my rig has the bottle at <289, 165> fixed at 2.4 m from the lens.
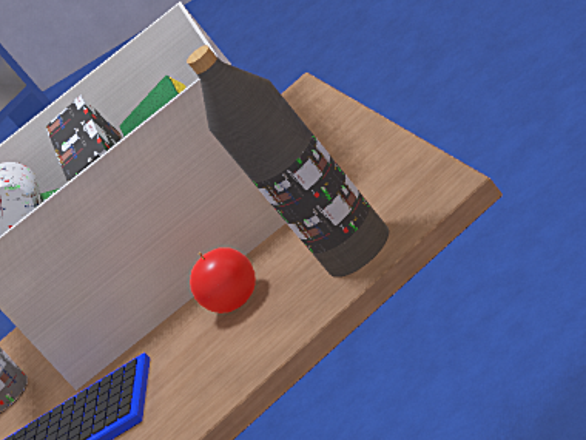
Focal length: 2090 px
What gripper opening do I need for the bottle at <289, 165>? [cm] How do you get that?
Depth ≈ 240.0 cm (as stated)
Endpoints: (252, 181), (311, 132)
Apparent size = √((311 - 252)² + (181 - 132)²) = 77 px
Real size = depth · apparent size / focal length = 240.0 · 77 / 2090 = 8.8 cm
